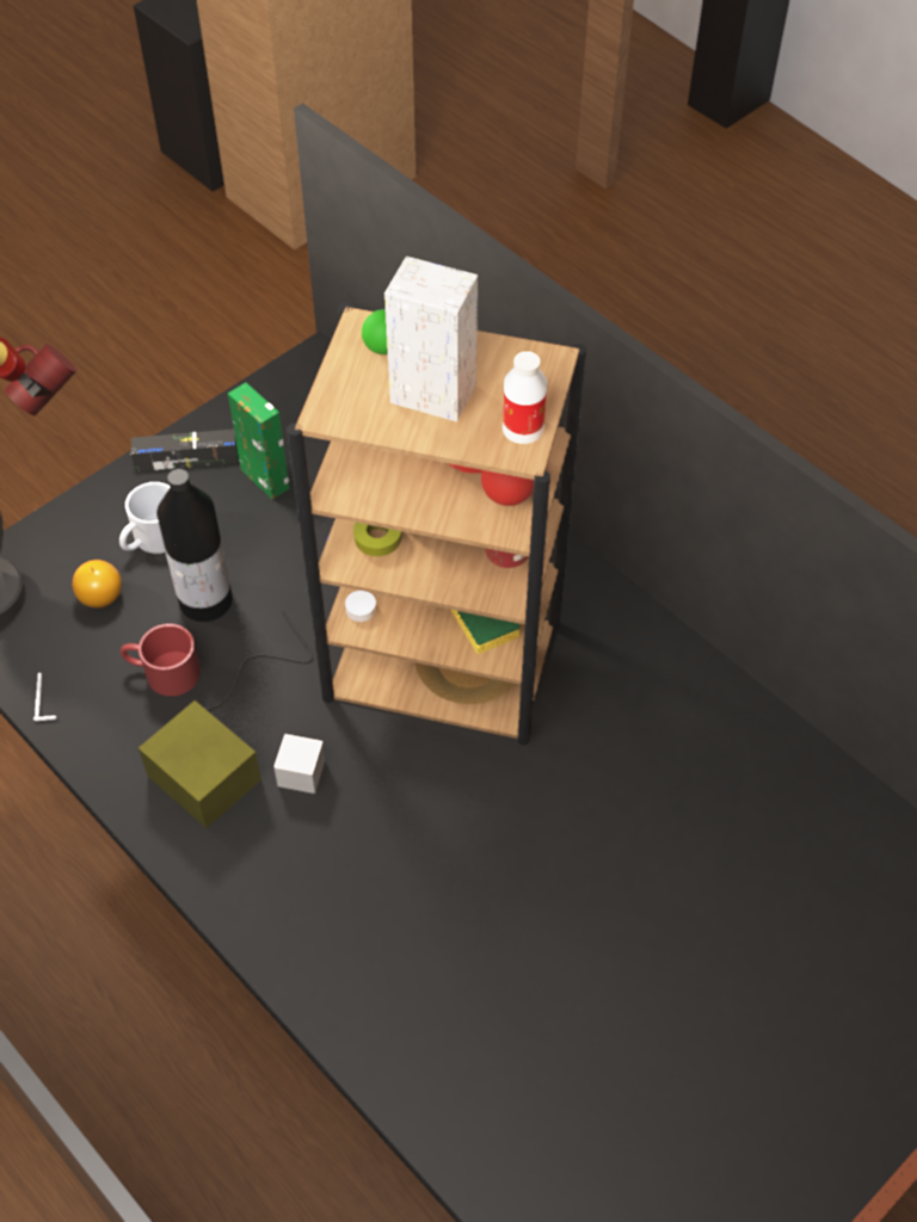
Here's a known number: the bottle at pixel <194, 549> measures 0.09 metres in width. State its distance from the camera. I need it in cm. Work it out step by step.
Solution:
Physical size = 9.0 cm (your figure)
Endpoints: (166, 552), (220, 538)
Size in pixels = sqrt((220 - 166)**2 + (552 - 538)**2) = 56 px
Focal length ~ 1540 px
Distance = focal length * physical size / size in pixels = 1540 * 9.0 / 56 = 247.5 cm
